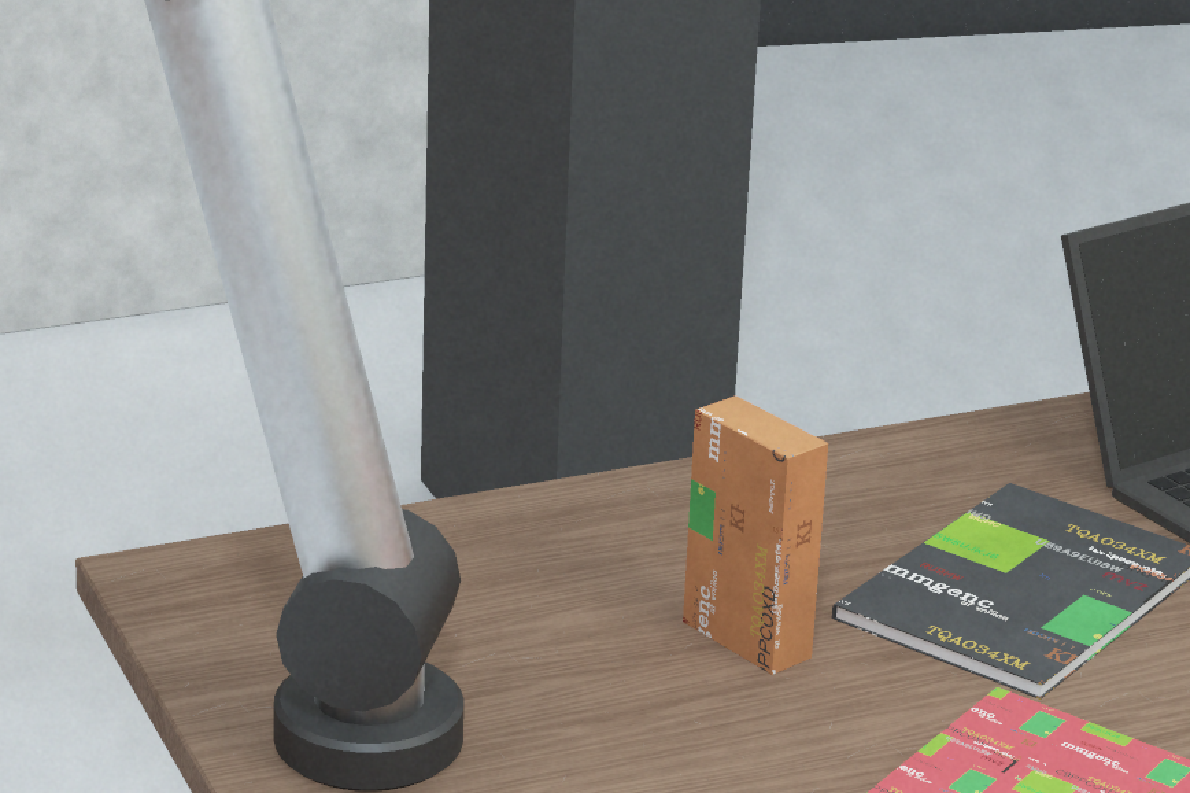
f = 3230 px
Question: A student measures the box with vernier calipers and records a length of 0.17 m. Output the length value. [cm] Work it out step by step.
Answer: Actual span = 17.0 cm (as stated)
There's nothing to calculate: the length is 17.0 cm.
